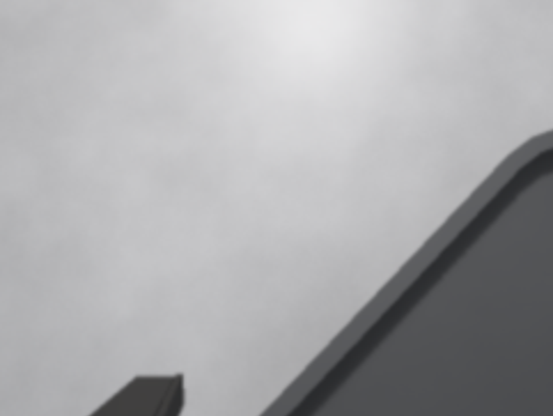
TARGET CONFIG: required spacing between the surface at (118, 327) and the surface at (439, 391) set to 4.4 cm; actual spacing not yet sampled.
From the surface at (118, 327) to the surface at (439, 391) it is 11.4 cm.
